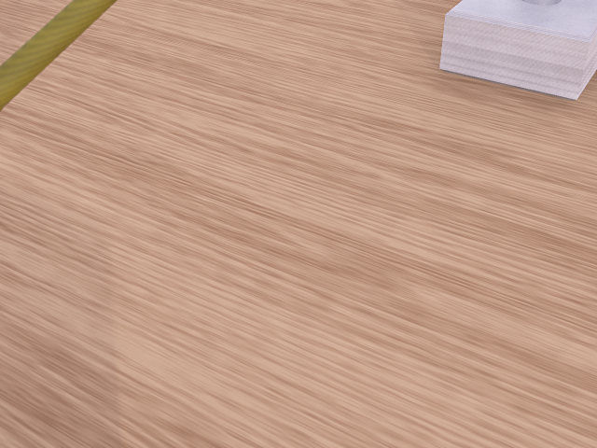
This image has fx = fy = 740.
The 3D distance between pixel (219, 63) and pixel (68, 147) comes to 9.6 centimetres.
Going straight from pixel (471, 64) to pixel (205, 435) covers 22.7 centimetres.
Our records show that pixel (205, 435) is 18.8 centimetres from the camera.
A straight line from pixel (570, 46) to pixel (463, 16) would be 4.9 centimetres long.
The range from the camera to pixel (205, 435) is 18.8 centimetres.
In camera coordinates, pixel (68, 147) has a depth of 30.4 centimetres.
